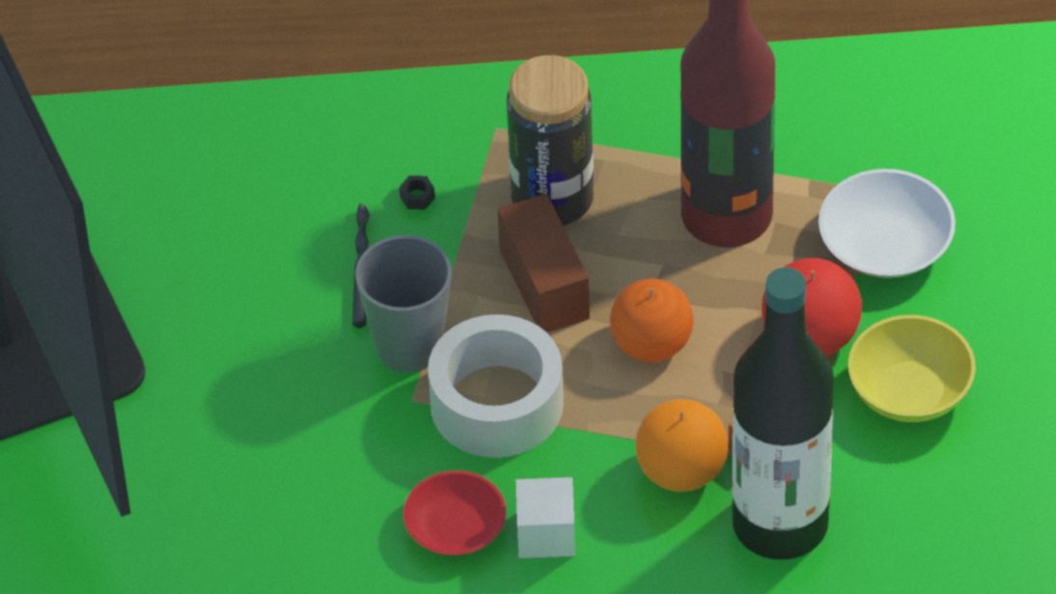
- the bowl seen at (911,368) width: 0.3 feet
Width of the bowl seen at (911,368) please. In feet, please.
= 0.3
